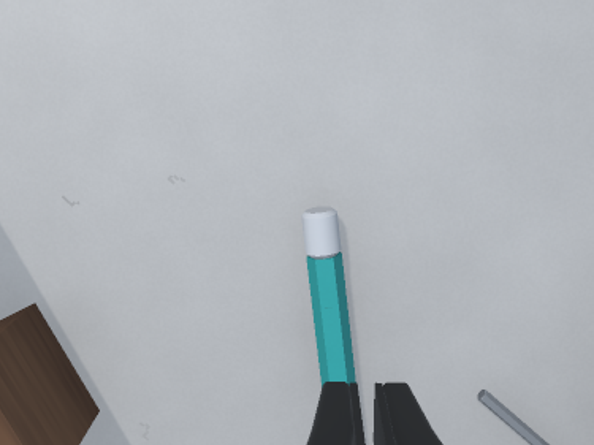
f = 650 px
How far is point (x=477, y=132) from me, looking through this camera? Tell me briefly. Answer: The depth is 152 mm.
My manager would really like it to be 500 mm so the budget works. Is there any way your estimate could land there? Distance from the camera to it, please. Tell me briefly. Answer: Close to 152 mm.
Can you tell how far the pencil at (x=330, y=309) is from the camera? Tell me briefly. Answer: About 155 mm from the camera.
